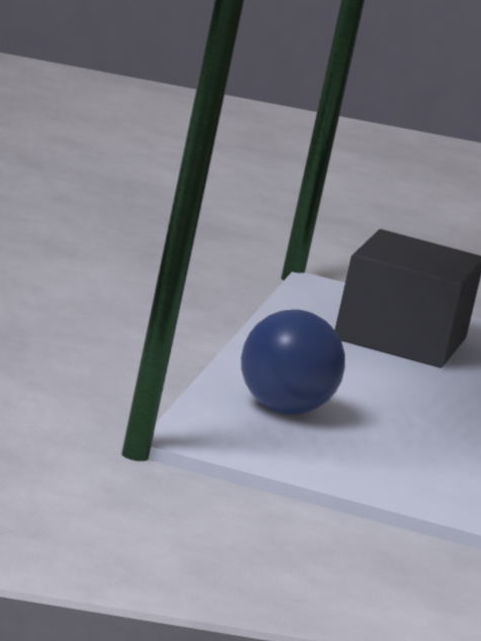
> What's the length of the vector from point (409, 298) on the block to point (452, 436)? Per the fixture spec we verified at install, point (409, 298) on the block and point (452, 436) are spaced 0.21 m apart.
0.21 m.
